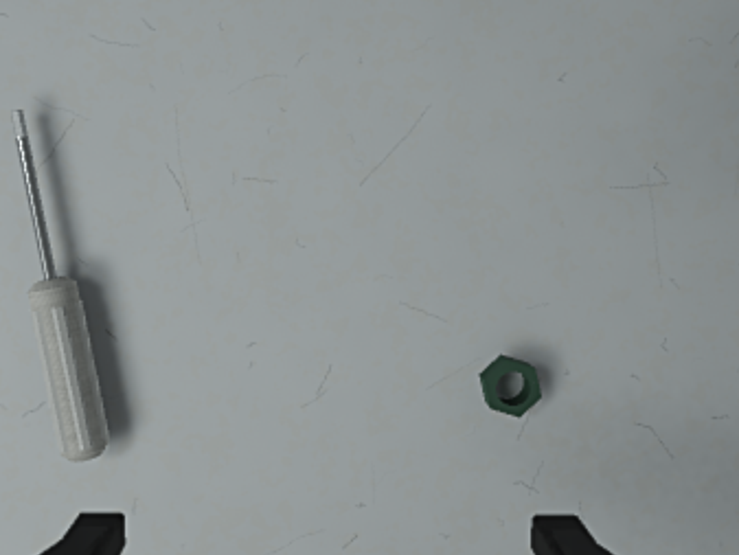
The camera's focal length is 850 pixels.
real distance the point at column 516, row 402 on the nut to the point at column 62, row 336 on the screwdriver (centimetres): 17
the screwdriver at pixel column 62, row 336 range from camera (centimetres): 30
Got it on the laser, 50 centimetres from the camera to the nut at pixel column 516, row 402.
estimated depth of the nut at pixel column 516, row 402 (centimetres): 50
